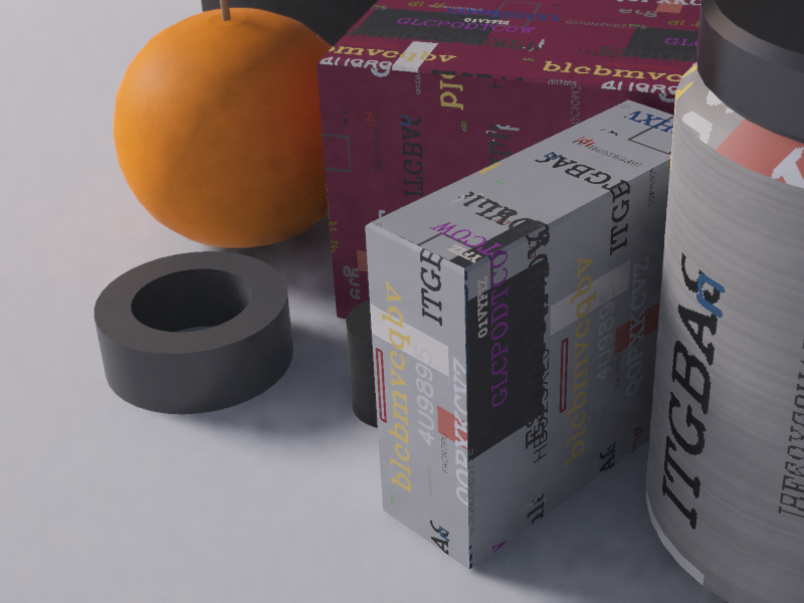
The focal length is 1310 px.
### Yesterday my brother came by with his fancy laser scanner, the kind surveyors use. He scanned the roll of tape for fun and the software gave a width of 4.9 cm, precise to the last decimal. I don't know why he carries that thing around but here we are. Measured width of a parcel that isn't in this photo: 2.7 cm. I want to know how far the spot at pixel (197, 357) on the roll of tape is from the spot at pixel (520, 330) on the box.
9.9 cm.

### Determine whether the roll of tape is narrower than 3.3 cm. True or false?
False.

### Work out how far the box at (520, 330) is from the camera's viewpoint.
26.3 cm.

